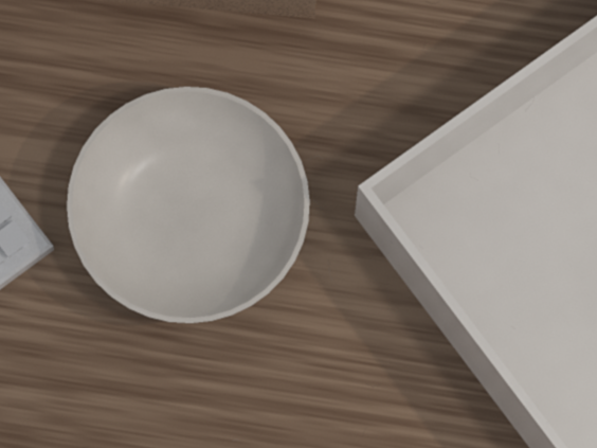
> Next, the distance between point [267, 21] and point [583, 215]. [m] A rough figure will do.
I'd say 0.2 metres.
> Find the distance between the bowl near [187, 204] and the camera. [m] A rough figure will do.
1.8 metres from the camera.
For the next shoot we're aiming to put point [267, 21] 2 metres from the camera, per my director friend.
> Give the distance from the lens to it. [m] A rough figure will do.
It's roughly 1.9 metres from the lens.
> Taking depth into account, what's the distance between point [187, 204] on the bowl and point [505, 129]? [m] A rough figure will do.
My estimate is 0.2 metres.
